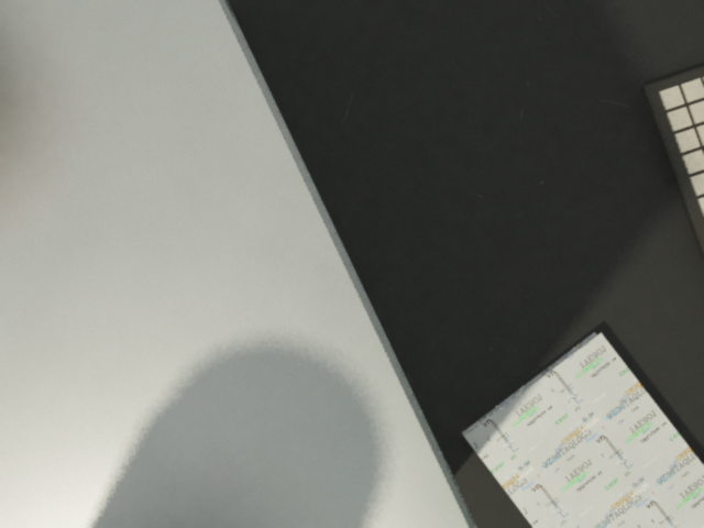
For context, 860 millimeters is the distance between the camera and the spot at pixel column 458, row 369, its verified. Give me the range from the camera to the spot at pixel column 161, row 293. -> 320 millimeters from the camera.
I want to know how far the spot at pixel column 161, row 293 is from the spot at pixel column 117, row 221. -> I get 30 millimeters.
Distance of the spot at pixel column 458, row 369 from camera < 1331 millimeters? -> Yes.
